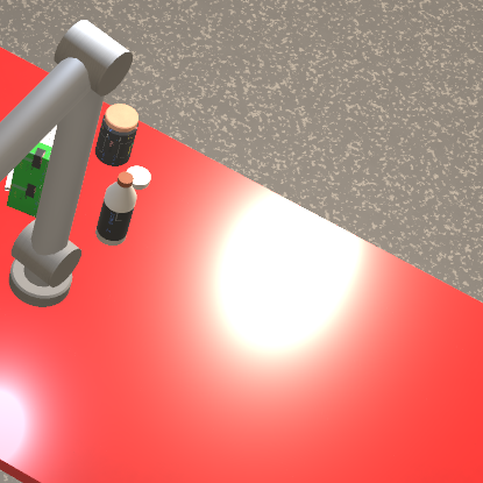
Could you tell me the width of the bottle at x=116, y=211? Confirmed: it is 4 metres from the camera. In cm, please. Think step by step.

Depth ≈ 400.0 cm, as given
Opposite edges: (103, 205), (131, 212)
Apparent span = √((131 - 103)² + (212 - 205)²) = 29 px
Focal length ≈ 2080 px
Actual span = depth · apparent span / focal length = 400.0 · 29 / 2080 = 5.6 cm
